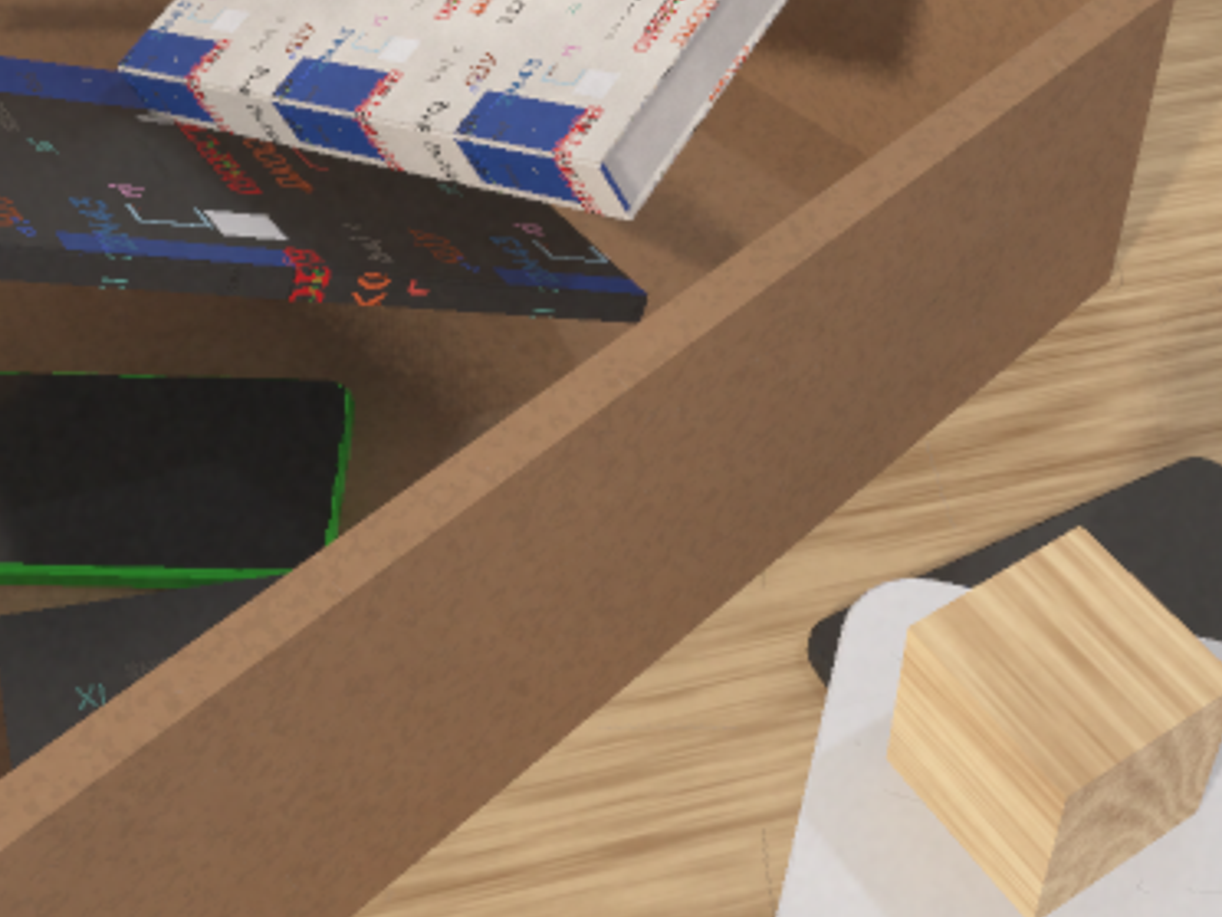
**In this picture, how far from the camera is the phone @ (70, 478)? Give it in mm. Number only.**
629

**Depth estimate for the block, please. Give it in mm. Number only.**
396

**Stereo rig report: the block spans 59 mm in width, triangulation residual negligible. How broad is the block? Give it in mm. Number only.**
59

